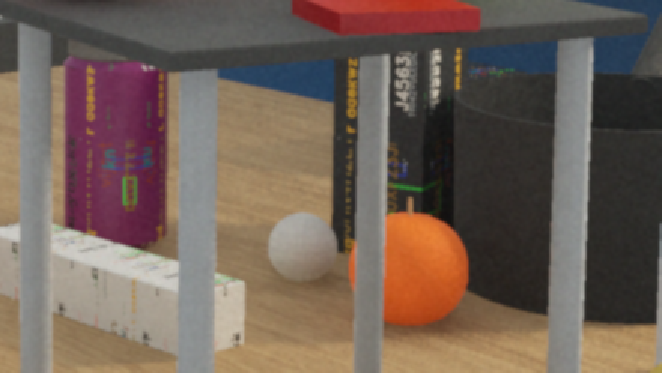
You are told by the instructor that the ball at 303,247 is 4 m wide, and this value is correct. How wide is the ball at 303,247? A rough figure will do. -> 4 m can't be right. It looks like about 4 cm.
